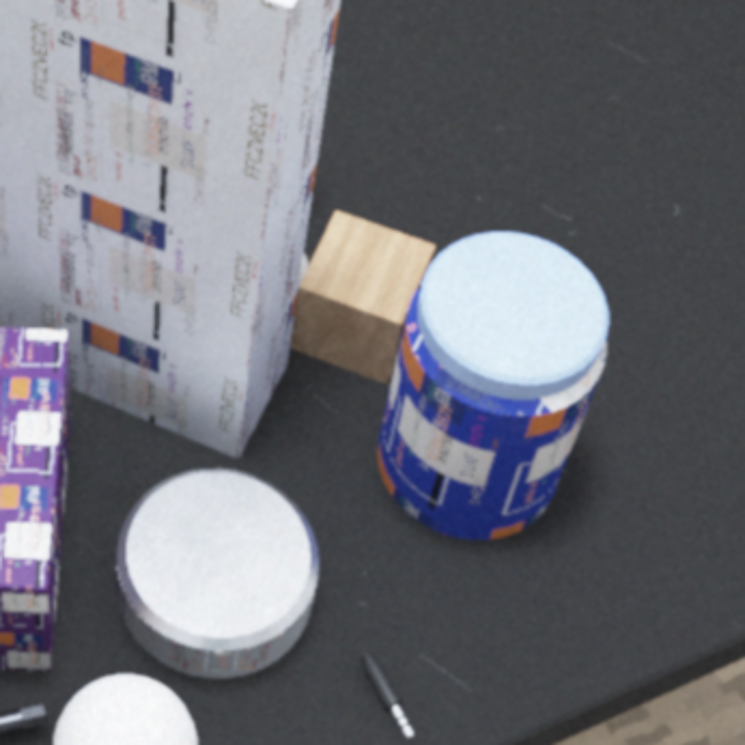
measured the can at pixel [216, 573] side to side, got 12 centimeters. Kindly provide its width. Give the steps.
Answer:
Actual size = 12.0 cm (given)
Answer: 12.0 cm
